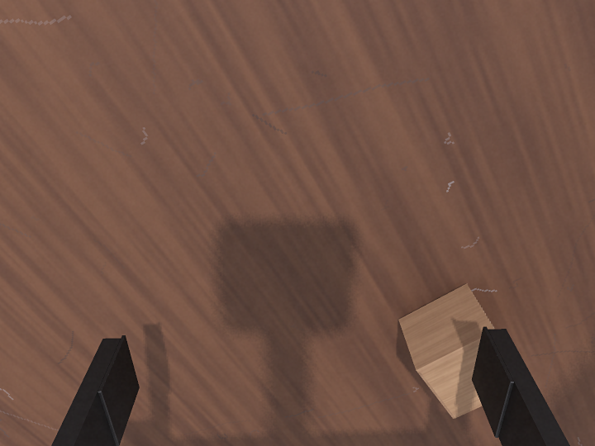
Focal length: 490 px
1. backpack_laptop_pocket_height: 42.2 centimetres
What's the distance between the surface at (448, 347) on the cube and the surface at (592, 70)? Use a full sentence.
The distance from the surface at (448, 347) on the cube to the surface at (592, 70) is 8.7 centimetres.
